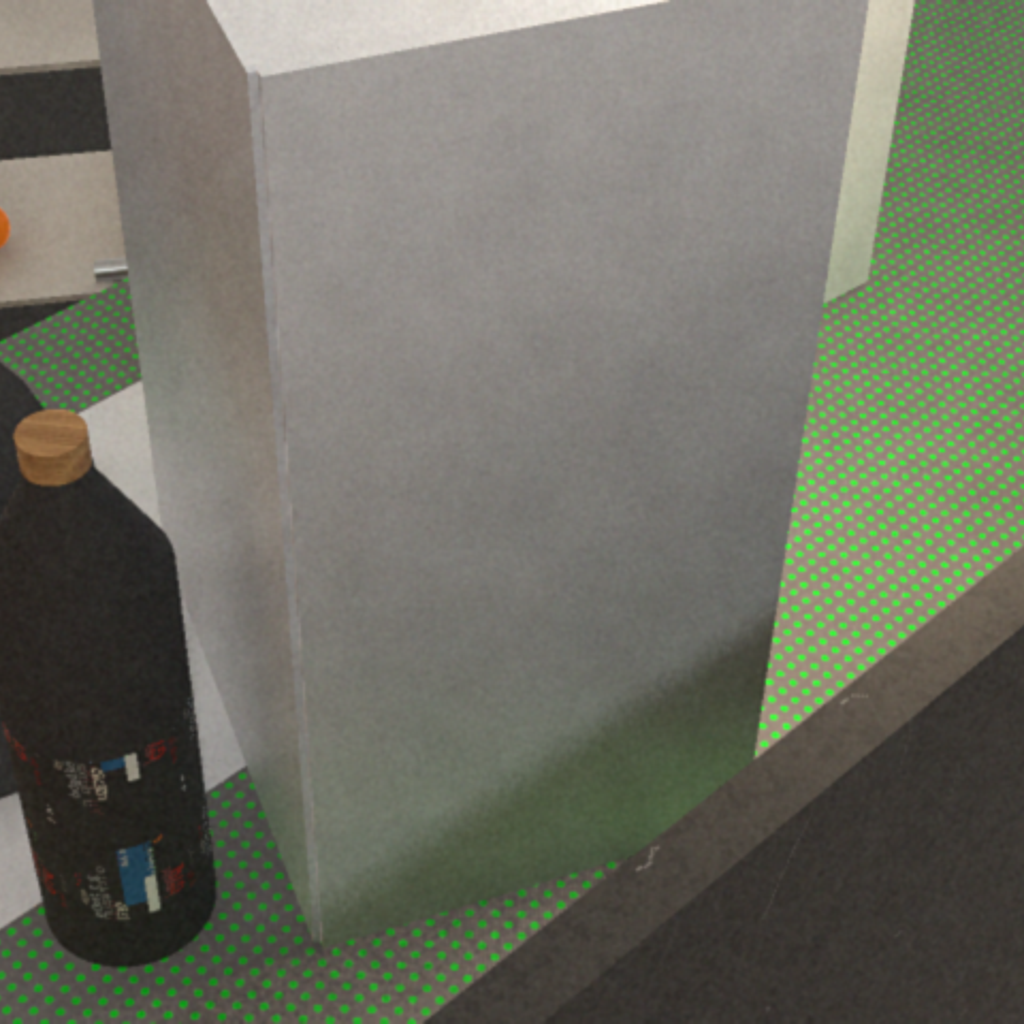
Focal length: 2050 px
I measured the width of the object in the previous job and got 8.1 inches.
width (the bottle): 3.3 inches.
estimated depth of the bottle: 35 inches.
